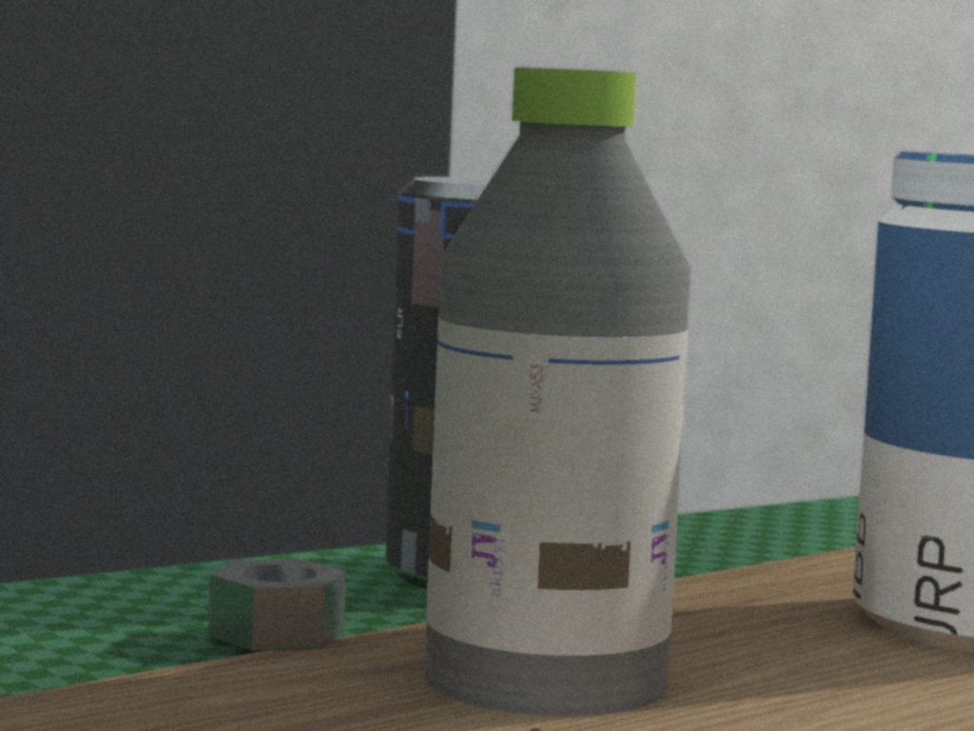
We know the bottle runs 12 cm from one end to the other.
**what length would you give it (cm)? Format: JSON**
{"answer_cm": 12}

